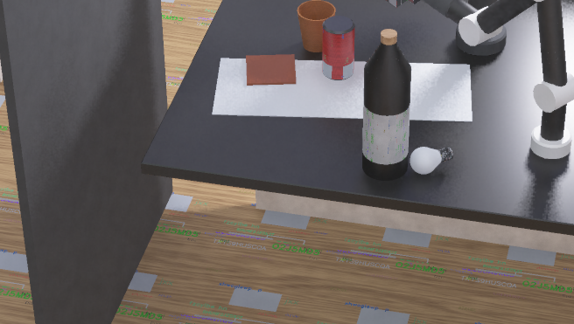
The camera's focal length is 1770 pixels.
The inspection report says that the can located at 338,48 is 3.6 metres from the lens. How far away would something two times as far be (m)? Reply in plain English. That would be 7.2 metres.
